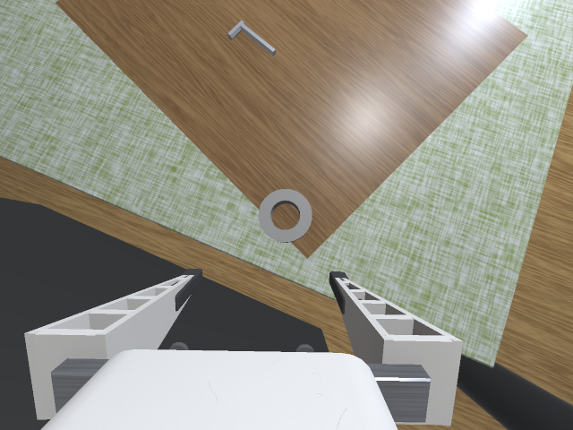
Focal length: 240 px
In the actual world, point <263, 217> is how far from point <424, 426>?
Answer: 135.9 centimetres.
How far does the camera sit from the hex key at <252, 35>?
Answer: 30.6 centimetres.
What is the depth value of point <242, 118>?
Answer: 29.8 centimetres.
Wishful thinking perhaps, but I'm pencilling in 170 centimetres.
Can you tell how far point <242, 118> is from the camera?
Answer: 29.8 centimetres.
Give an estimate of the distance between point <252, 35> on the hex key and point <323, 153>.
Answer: 17.9 centimetres.
